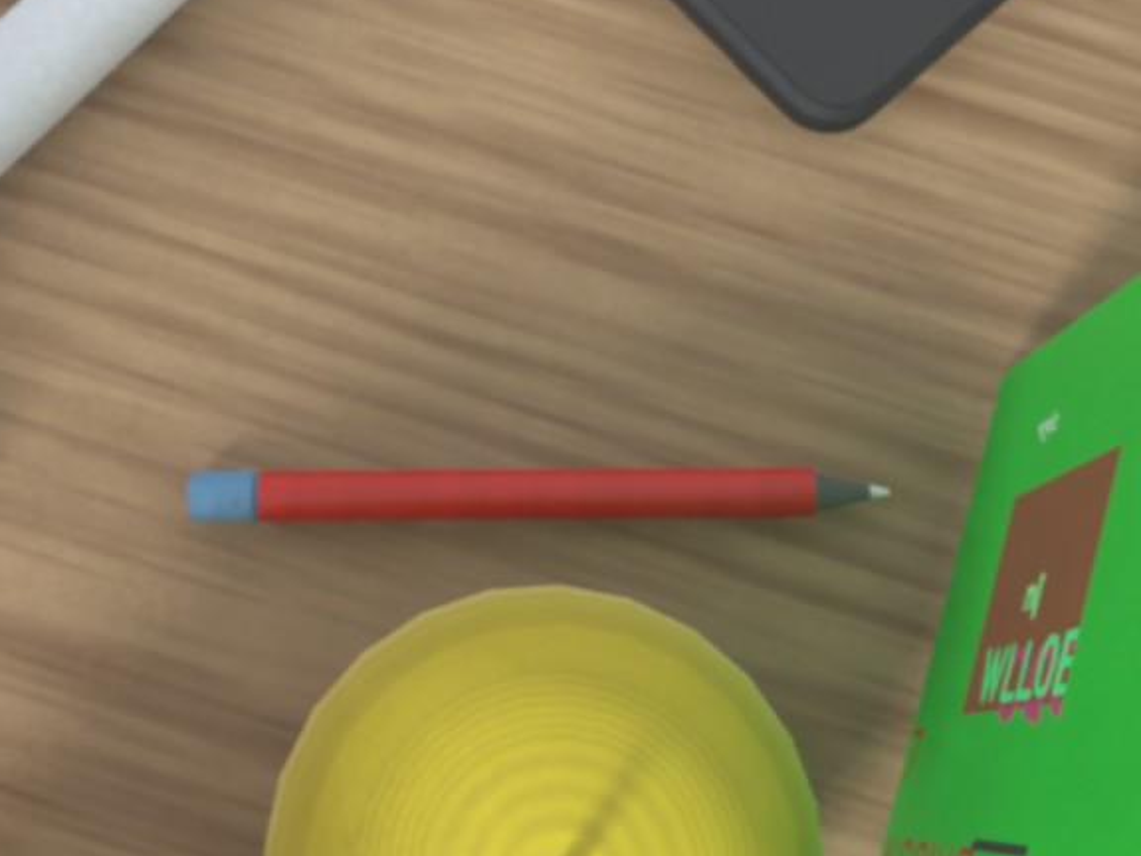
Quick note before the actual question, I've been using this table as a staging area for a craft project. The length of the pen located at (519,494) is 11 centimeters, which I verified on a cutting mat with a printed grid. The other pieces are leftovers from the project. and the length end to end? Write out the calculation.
Real span = 11.0 cm (your figure)
No estimate is needed, so the answer is 11.0 cm.
